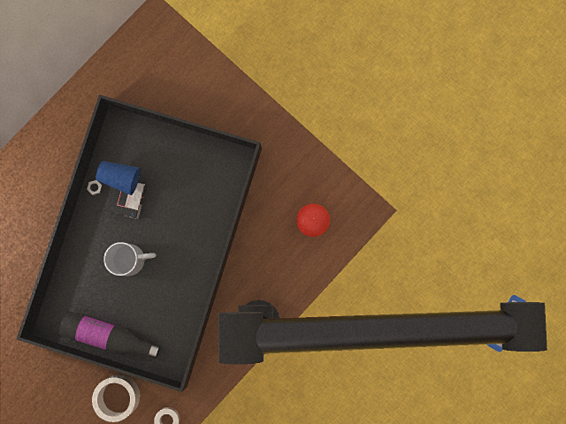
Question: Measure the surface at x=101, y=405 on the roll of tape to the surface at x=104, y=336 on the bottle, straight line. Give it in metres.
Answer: 0.17 m.

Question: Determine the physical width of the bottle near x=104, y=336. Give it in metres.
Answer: 0.06 m.

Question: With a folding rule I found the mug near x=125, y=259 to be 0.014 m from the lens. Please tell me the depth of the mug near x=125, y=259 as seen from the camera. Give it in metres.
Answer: I think there's been a mix-up: it looks like 1.65 m, not 0.014 m.

